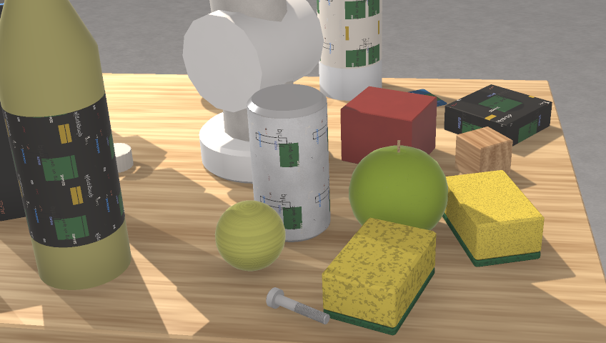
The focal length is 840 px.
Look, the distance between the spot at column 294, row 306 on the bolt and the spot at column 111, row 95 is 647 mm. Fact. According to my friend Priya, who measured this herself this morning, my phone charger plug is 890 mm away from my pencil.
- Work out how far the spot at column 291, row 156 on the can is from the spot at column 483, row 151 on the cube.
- 258 mm
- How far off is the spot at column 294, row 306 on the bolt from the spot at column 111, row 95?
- 647 mm
